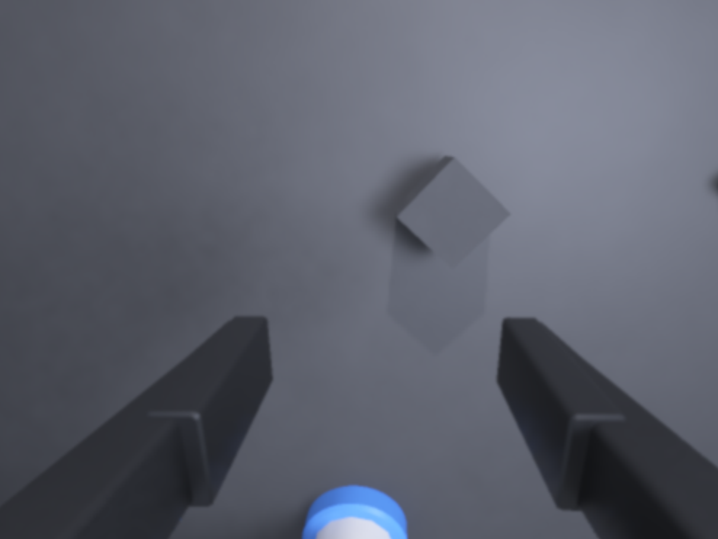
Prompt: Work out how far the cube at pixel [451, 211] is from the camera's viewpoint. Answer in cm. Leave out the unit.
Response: 20.8

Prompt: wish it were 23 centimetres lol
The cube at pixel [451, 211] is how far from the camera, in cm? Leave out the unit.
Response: 20.8

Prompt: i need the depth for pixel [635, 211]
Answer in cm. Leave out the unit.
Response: 24

